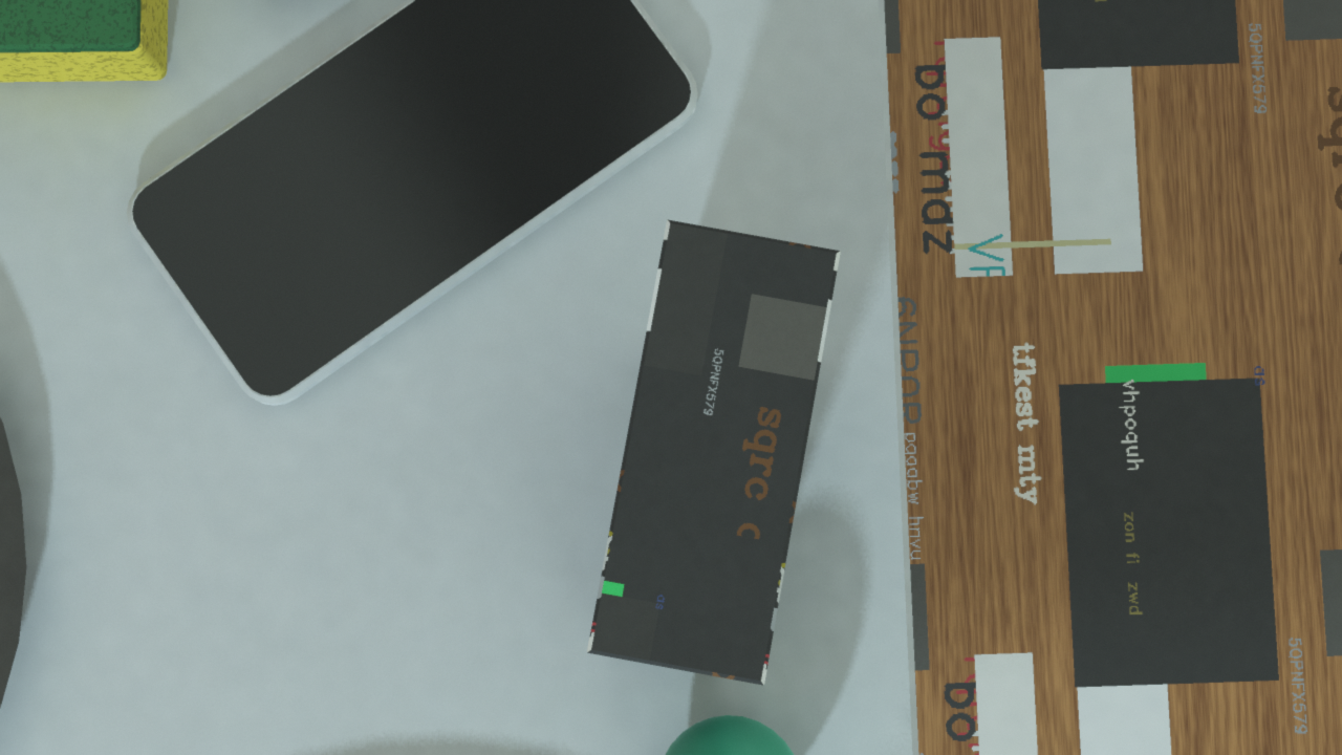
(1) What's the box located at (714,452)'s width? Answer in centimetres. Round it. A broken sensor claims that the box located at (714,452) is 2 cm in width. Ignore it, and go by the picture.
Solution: about 4 cm
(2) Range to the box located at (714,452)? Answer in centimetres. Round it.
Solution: about 44 cm
